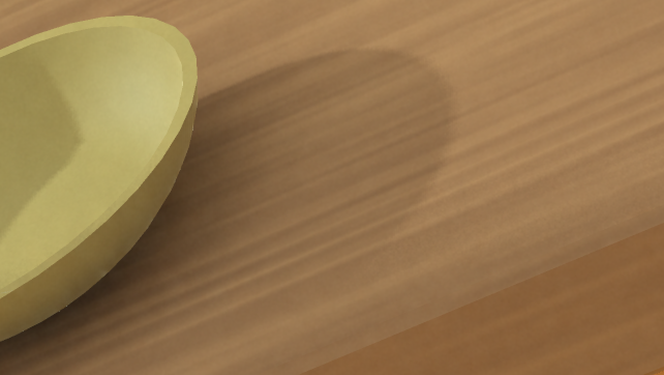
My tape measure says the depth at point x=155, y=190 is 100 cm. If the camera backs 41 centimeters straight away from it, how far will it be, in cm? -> 141 centimeters
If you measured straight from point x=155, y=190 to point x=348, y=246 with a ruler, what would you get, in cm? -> Approximately 3.9 centimeters
